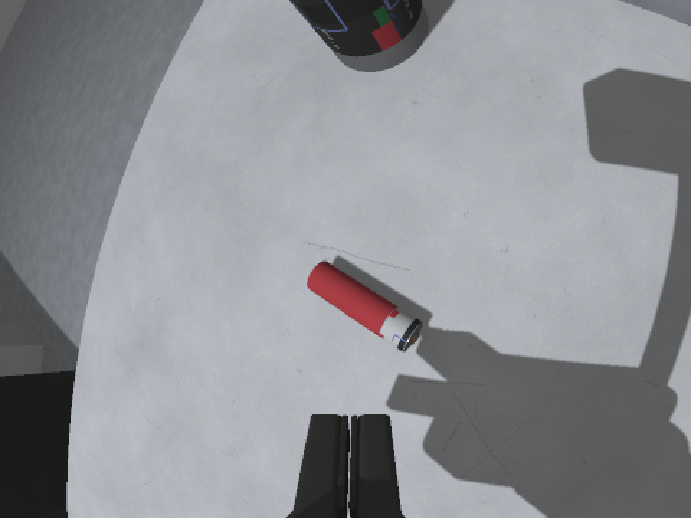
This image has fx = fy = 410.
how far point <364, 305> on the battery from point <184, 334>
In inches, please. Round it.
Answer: roughly 5 inches
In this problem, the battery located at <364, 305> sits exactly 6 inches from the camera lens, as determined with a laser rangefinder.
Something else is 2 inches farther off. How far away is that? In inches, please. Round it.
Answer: 8 inches
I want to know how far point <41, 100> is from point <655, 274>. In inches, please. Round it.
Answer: roughly 99 inches
